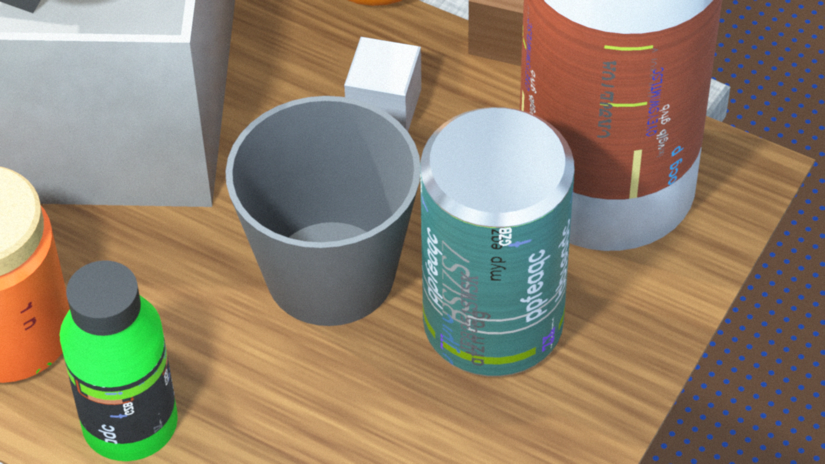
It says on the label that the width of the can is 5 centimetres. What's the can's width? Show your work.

Actual size ≈ 5.0 cm (from the question)
So the width is 5.0 cm.
